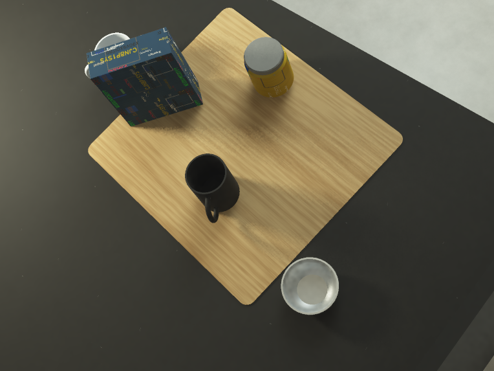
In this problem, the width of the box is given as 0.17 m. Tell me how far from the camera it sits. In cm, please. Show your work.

Physical span ≈ 17.0 cm (as stated)
Opposite edges: (102, 92), (188, 64)
Apparent span = sqrt((188 - 102)^2 + (92 - 64)^2) = 90 px
Focal length ≈ 820 px
Distance = focal length * physical span / apparent span = 820 * 17.0 / 90 = 154.9 cm
